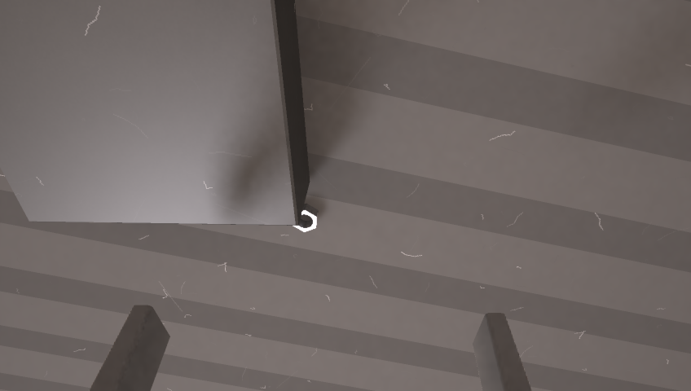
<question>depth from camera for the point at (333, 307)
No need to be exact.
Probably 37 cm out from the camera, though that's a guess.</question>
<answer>approximately 20 cm</answer>
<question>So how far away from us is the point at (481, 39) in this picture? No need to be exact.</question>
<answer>approximately 13 cm</answer>
